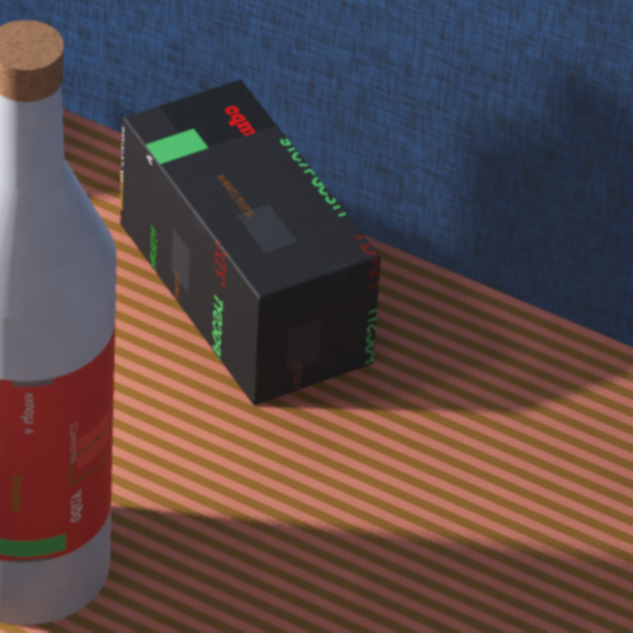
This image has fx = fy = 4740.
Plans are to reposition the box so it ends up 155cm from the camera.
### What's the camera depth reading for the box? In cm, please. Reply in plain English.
The distance between the lens and the box is 213 cm.

